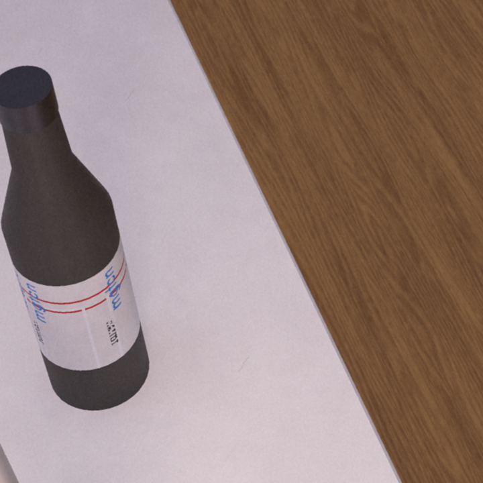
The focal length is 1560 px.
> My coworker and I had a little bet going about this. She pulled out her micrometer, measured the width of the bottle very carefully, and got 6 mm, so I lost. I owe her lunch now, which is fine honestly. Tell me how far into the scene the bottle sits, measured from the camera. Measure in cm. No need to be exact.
About 80 cm from the camera.
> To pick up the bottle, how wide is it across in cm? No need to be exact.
It looks closer to 6 cm, so I'd double-check that 6 mm.
